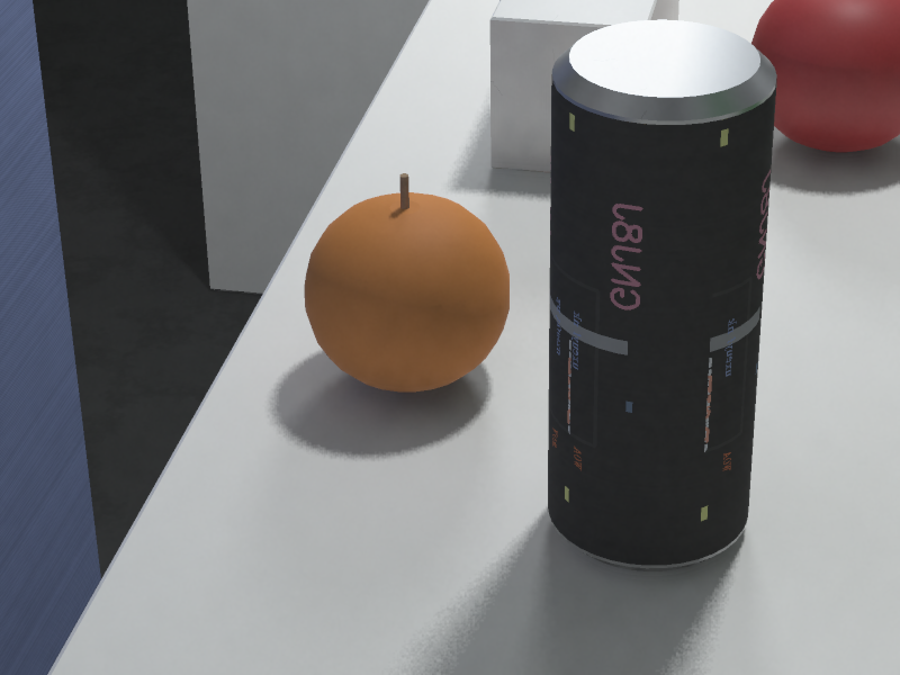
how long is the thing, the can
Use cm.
13.9
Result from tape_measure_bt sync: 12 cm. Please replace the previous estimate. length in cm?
12
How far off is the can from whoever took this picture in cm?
45.5
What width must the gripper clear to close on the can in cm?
4.5
